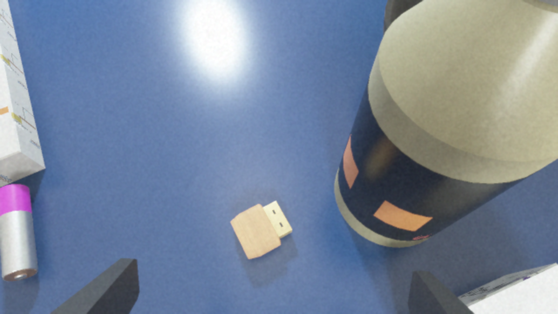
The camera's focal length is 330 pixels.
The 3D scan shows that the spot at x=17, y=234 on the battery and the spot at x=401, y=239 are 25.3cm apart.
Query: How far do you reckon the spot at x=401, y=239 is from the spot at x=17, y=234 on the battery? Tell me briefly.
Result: From what you told me, 25.3cm.
